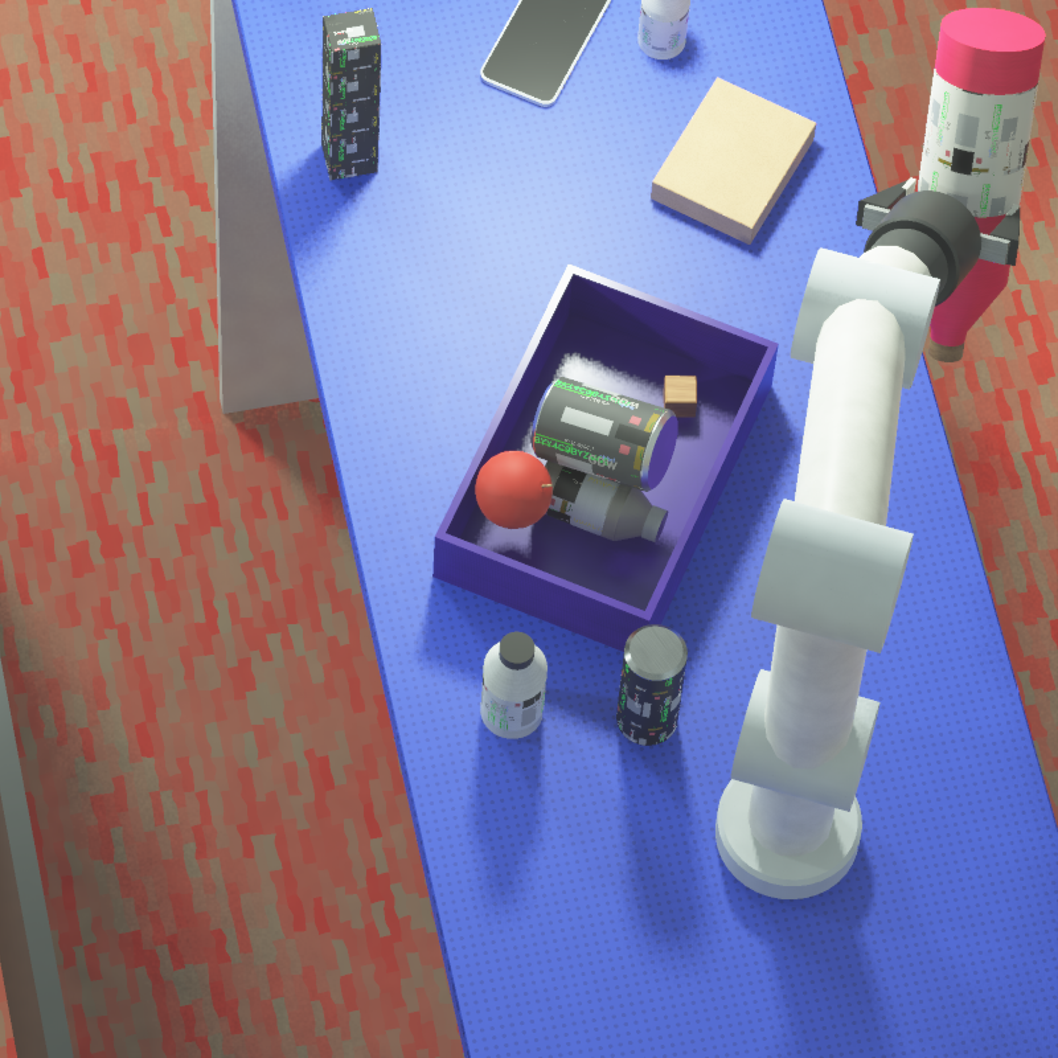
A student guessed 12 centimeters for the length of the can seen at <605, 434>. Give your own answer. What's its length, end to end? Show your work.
Depth ≈ 462.3 cm
Edge pixels: (536, 412), (672, 455)
Size in pixels = √((672 - 536)² + (455 - 412)²) = 143 px
Focal length ≈ 5350 px
Physical size = depth × size in pixels / focal length = 462.3 × 143 / 5350 = 12.4 cm
